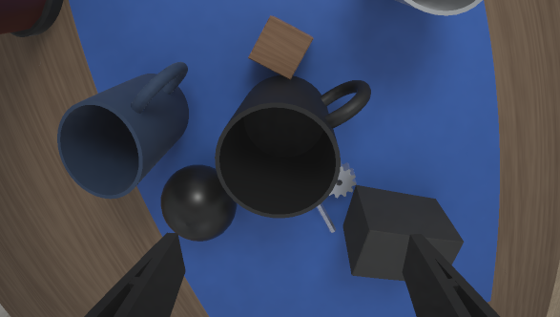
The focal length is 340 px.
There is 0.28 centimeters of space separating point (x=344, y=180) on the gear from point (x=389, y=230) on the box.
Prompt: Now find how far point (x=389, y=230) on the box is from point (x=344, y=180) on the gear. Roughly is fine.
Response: It looks closer to 7 centimeters, so I'd double-check that 0.28 centimeters.

